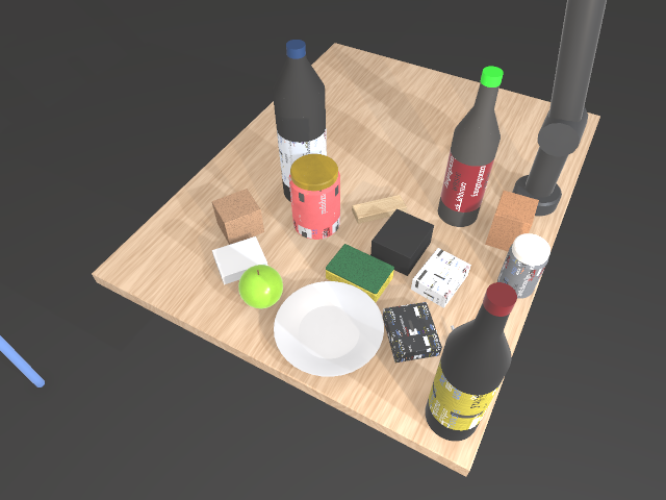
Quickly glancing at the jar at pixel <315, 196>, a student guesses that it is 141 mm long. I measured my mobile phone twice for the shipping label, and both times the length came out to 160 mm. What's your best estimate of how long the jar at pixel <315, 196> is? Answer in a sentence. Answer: It measures roughly 152 mm.
